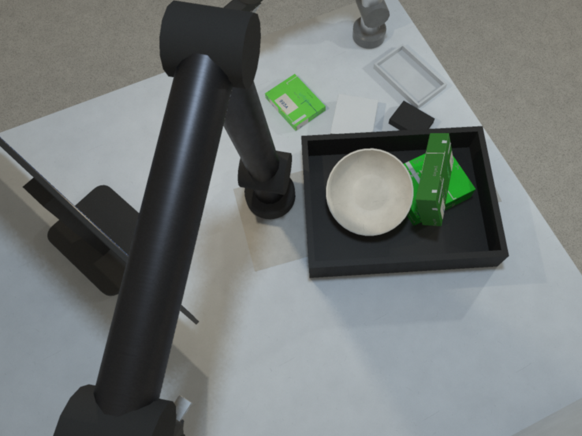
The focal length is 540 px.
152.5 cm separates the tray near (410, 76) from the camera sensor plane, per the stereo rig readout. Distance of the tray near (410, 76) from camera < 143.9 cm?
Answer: no
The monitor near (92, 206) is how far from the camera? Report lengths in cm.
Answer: 141 cm
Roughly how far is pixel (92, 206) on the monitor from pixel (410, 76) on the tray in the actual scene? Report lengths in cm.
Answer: 93.7 cm
